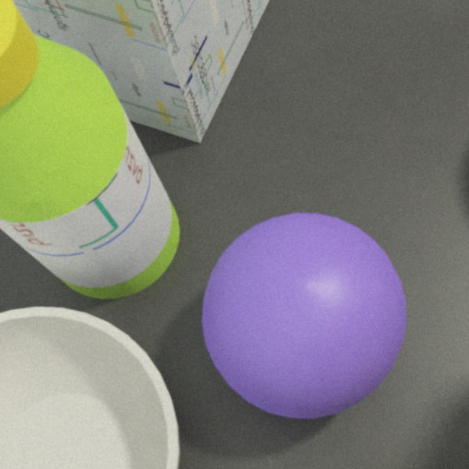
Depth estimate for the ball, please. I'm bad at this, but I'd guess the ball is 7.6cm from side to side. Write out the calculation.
Physical size ≈ 6.2 cm
Edges: (212, 273), (395, 357)
Size in pixels = √((395 - 212)² + (357 - 273)²) = 201 px
Focal length ≈ 680 px
Depth = focal length · physical size / size in pixels = 680 · 6.2 / 201 = 21.0 cm
